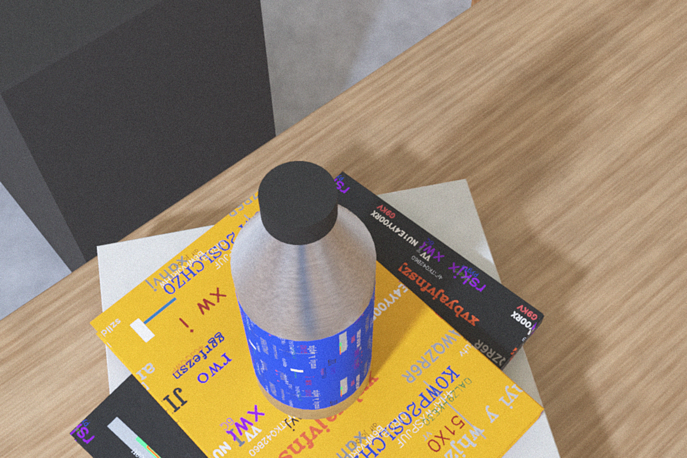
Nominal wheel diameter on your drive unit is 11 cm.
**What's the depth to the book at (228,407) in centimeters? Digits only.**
47.5

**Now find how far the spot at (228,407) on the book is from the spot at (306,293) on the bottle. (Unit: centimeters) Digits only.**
13.7

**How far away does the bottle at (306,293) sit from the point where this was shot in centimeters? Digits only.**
36.5

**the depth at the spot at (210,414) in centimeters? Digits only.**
47.4

